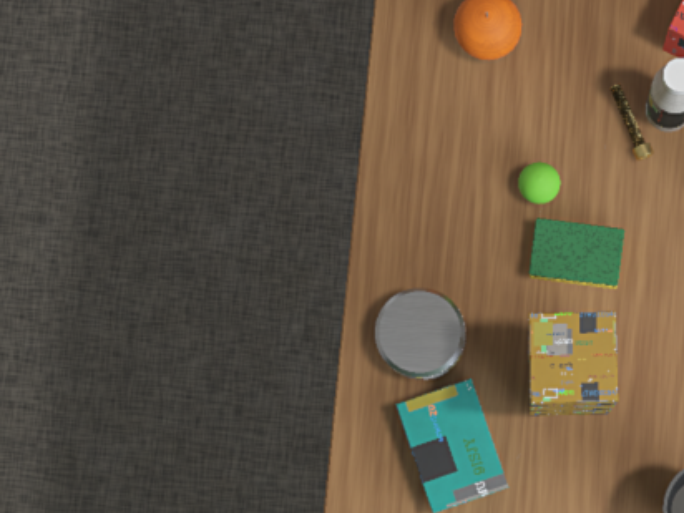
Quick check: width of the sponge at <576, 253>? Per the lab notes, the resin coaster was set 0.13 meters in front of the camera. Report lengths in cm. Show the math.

Distance ≈ 158.1 cm
Edges: (533, 247), (619, 258)
Span in pixels = √((619 - 533)² + (258 - 247)²) = 87 px
Focal length ≈ 1660 px
Physical span = distance · span in pixels / focal length = 158.1 · 87 / 1660 = 8.3 cm
